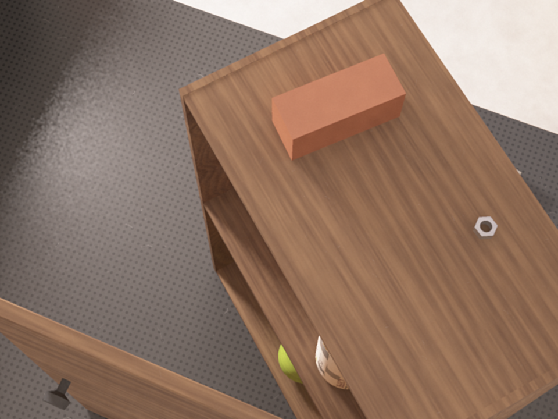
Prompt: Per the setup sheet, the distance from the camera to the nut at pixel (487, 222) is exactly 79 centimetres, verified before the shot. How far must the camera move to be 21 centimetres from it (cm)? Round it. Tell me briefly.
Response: That comes to 58 centimetres.

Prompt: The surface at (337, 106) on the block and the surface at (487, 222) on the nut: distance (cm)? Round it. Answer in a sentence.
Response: The Euclidean distance from the surface at (337, 106) on the block to the surface at (487, 222) on the nut measures 15 centimetres.

